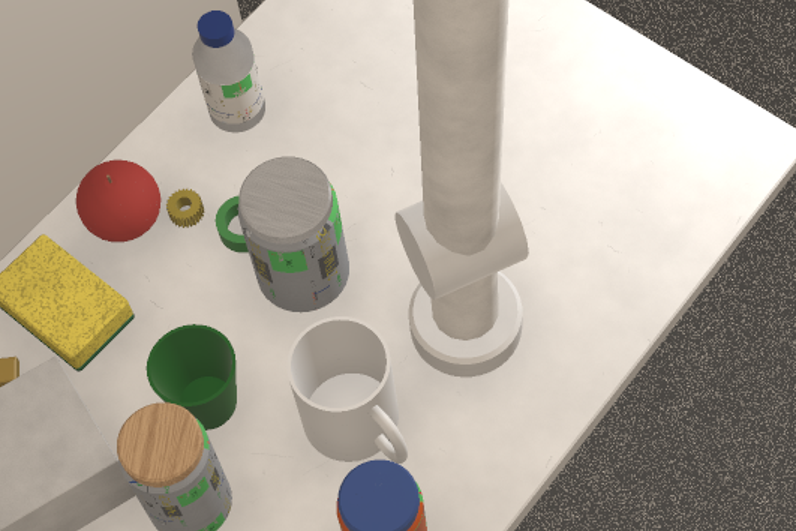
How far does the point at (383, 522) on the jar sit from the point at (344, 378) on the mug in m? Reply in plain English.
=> ~0.2 meters
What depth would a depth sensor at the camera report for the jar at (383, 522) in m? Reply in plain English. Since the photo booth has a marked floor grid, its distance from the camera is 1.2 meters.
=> Using the given value, 1.2 meters.
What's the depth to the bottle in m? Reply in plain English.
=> Depth: 1.4 meters.
